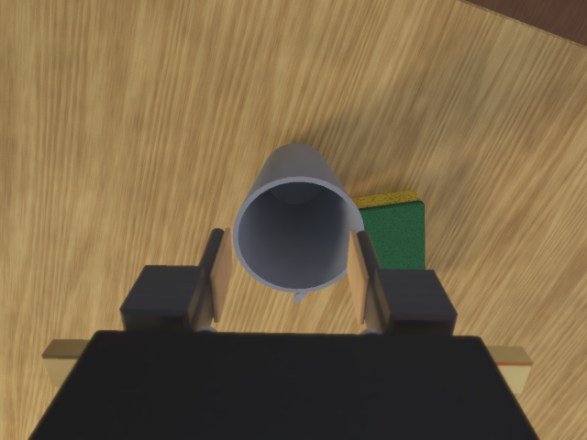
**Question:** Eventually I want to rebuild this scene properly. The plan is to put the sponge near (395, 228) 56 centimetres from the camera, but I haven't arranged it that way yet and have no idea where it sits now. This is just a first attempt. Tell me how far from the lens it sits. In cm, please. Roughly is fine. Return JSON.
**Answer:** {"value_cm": 32}

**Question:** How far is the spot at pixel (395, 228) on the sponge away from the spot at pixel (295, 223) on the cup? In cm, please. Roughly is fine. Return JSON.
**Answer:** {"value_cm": 8}

